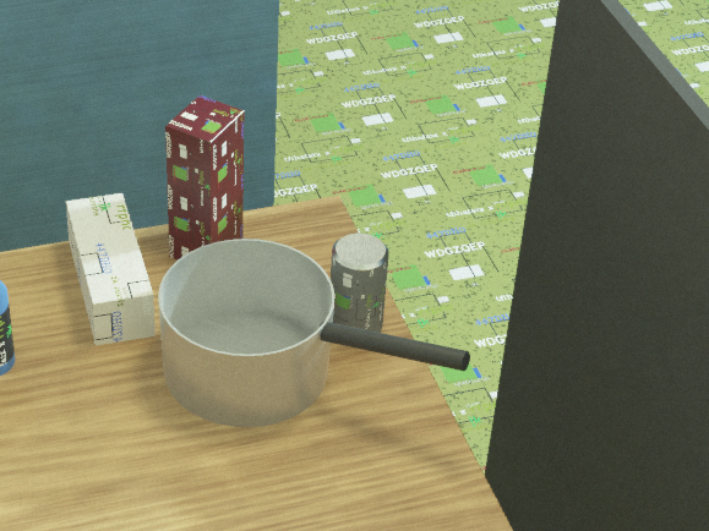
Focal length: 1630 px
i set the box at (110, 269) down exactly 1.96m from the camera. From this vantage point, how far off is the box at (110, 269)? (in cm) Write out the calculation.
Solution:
Distance = 196.0 cm, as given
No estimate is needed, so the answer is 196.0 cm.
